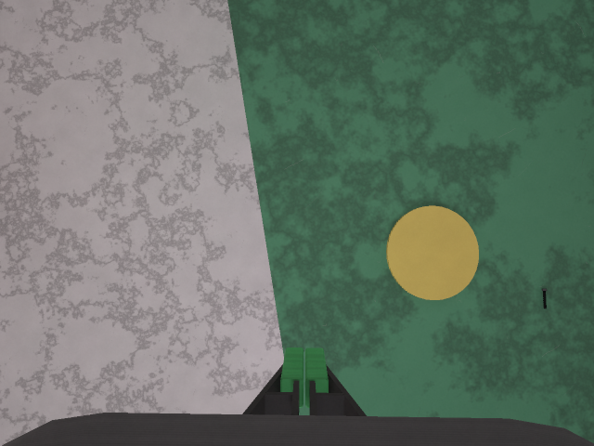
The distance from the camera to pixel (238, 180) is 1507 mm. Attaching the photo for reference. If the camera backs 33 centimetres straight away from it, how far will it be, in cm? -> 183.7 centimetres
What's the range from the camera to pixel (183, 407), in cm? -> 143 centimetres
